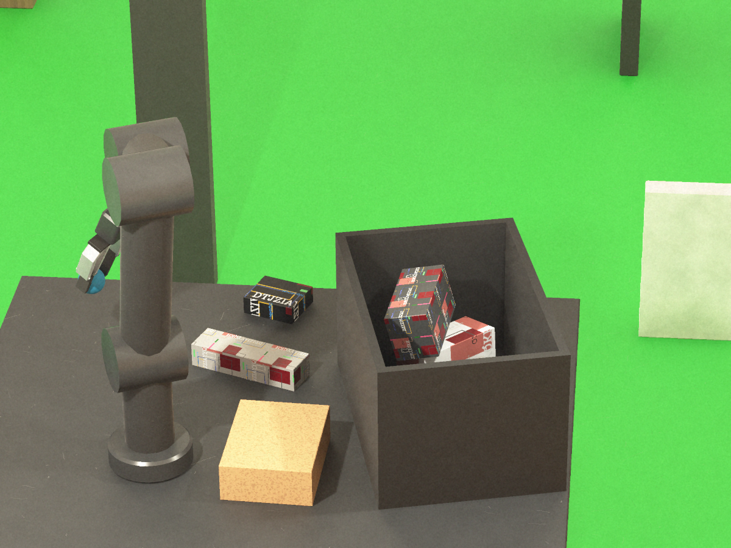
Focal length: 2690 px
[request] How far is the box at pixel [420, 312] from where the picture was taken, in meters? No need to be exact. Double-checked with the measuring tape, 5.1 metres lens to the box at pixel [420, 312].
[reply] 5.1
